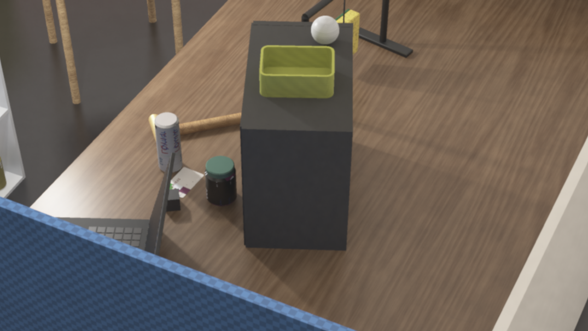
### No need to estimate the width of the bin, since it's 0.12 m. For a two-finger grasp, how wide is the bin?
0.12 m

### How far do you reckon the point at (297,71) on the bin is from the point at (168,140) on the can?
0.29 m

